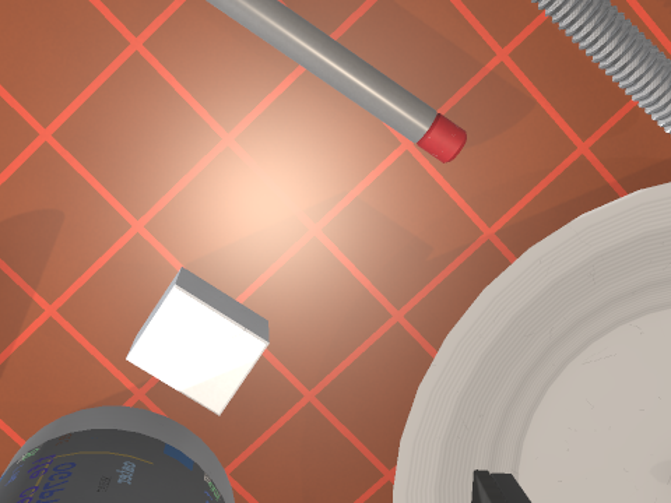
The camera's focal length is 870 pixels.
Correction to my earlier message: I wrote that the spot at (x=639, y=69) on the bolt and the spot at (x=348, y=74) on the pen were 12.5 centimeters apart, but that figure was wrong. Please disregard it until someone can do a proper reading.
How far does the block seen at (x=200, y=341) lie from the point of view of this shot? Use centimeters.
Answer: 20 centimeters.
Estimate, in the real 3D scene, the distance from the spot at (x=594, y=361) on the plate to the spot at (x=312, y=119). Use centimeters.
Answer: 9.5 centimeters.
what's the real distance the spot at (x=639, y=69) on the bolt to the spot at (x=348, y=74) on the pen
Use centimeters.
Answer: 6.5 centimeters.
